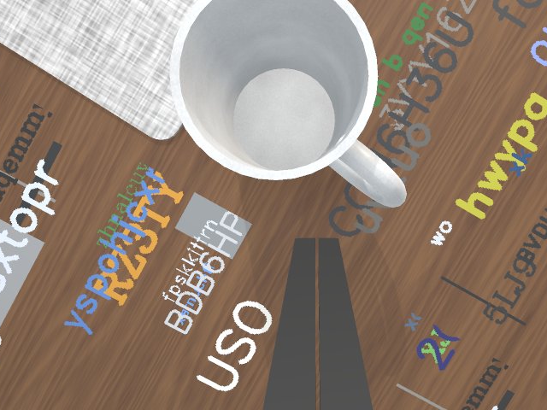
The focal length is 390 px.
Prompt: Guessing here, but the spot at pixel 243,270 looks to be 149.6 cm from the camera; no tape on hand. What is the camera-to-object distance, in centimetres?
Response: 24.4 cm

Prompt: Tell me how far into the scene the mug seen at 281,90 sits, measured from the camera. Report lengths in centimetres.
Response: 22.9 cm

